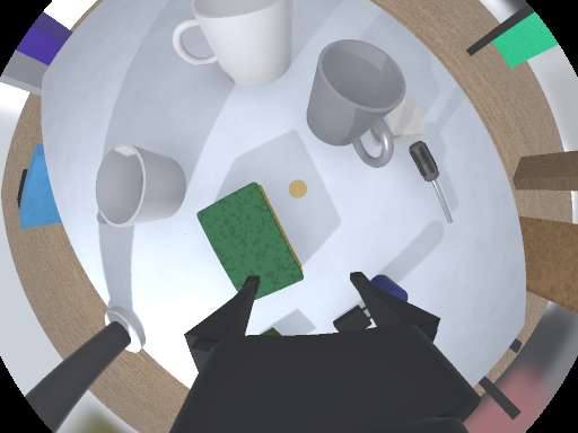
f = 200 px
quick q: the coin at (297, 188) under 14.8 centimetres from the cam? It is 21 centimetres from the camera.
No.
